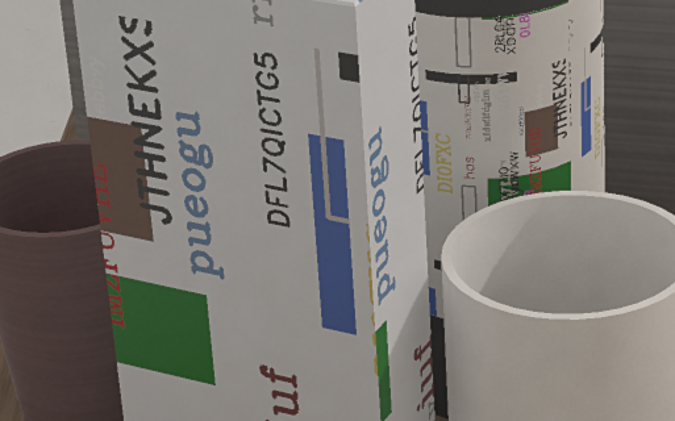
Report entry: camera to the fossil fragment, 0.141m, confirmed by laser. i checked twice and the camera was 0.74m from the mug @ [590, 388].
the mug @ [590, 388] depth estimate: 0.74m.
